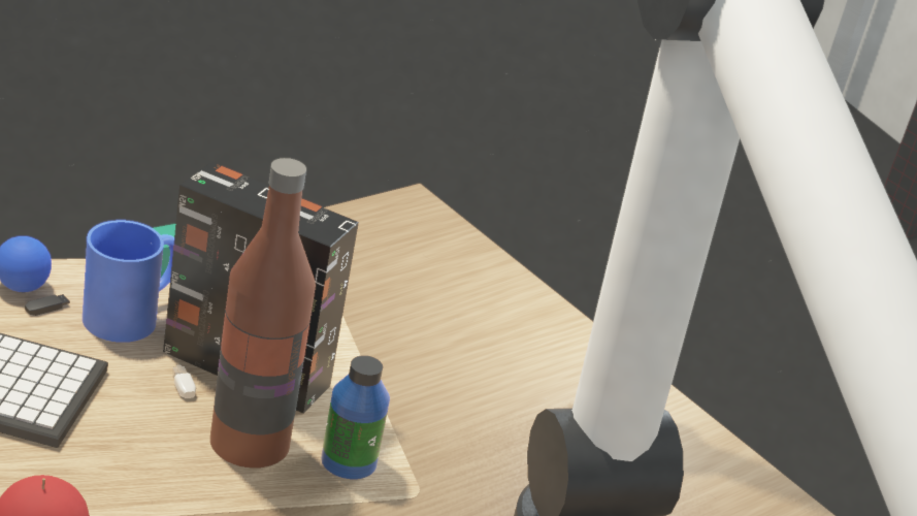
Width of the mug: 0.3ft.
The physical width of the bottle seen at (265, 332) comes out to 0.3ft.
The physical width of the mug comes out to 0.3ft.
